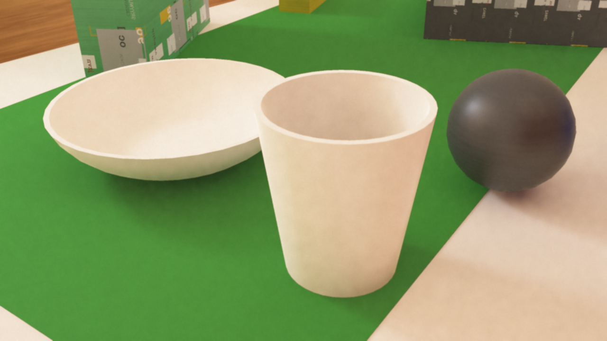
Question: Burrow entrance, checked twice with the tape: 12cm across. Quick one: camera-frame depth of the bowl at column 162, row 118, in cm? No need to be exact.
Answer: approx. 42cm

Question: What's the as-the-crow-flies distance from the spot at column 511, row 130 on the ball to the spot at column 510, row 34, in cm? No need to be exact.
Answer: approx. 29cm

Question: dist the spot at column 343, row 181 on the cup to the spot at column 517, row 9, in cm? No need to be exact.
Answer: approx. 40cm

